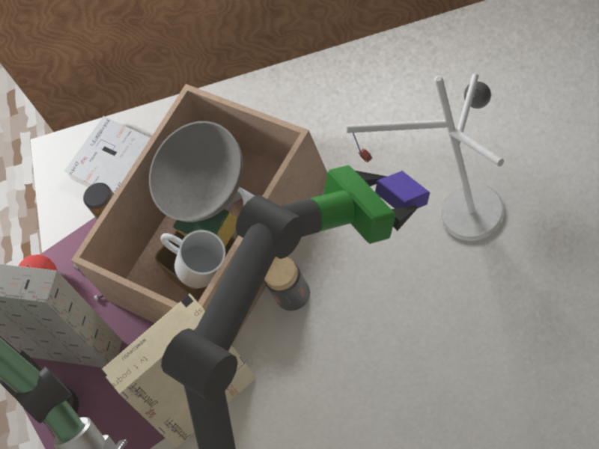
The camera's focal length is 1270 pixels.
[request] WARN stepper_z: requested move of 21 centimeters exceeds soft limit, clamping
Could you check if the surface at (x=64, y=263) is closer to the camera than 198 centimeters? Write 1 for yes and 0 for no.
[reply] 0
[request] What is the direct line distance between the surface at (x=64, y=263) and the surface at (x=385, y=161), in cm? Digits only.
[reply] 63
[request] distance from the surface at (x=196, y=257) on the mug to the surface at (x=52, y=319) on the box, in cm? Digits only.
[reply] 27
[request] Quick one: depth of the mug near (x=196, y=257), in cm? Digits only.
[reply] 217
